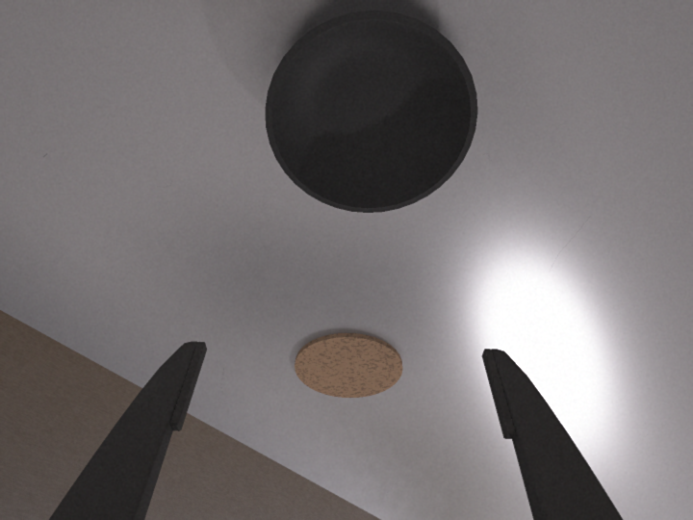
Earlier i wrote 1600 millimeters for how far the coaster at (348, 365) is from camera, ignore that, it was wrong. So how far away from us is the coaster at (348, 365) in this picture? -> around 357 millimeters
